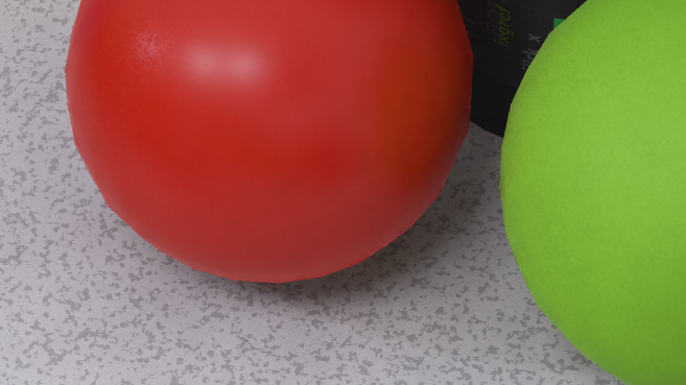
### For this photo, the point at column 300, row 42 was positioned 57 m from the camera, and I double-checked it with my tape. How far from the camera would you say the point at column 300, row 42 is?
I think there's been a mix-up: it looks like 56.7 centimetres, not 57 m.

